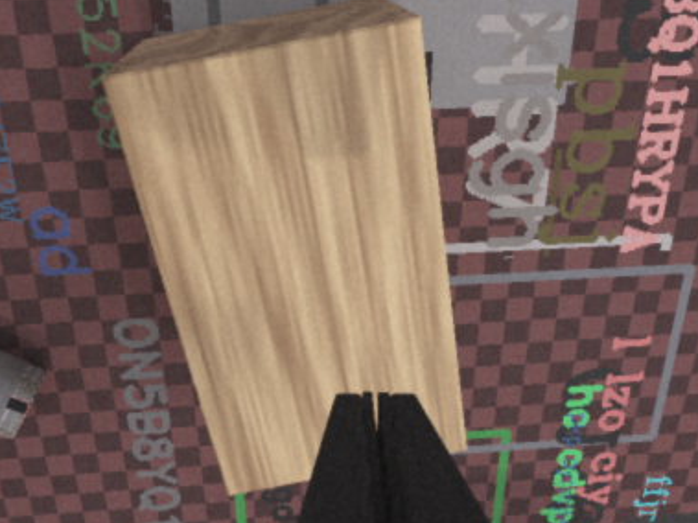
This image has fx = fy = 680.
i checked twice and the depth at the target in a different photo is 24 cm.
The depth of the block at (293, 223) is 13.8 cm.
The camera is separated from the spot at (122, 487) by 22.6 cm.
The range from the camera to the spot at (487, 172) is 19.2 cm.
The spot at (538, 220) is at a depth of 20 cm.
